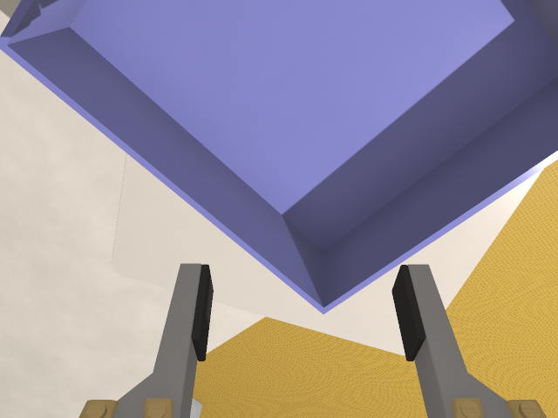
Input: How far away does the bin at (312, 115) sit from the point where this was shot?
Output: 35.4 cm.
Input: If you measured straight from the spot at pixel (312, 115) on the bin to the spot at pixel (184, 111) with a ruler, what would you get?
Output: 10.6 cm.
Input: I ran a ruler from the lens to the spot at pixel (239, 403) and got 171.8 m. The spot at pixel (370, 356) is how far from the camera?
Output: 153.1 cm.
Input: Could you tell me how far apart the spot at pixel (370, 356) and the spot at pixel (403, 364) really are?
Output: 12.2 cm.
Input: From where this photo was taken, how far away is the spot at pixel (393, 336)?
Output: 47.4 cm.
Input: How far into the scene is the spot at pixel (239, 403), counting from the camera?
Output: About 171.8 cm, going by the photo. Is 171.8 m a typo?
